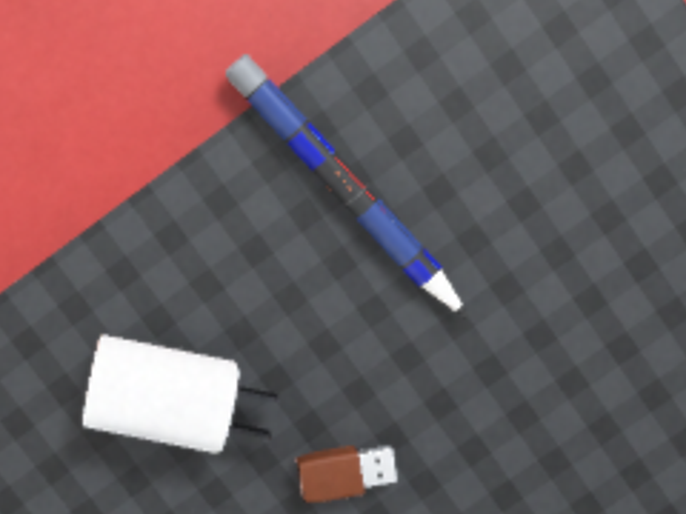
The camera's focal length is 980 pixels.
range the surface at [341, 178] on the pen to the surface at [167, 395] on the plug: 9 centimeters
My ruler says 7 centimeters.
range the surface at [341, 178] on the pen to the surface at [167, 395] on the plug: 7 centimeters
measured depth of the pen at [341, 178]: 25 centimeters
